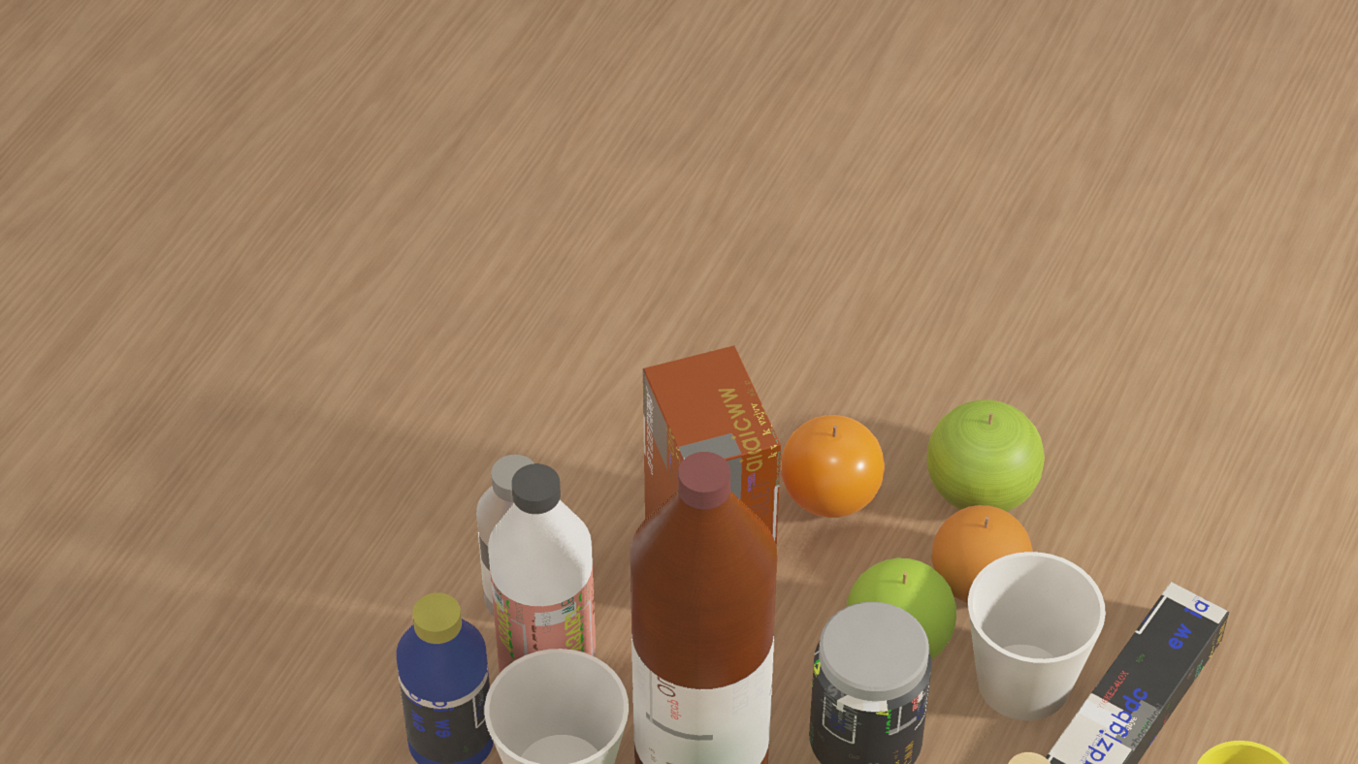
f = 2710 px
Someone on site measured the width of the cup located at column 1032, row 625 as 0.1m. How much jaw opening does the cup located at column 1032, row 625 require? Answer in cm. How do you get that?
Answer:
Real span ≈ 10.0 cm, as given
Answer: 10.0 cm
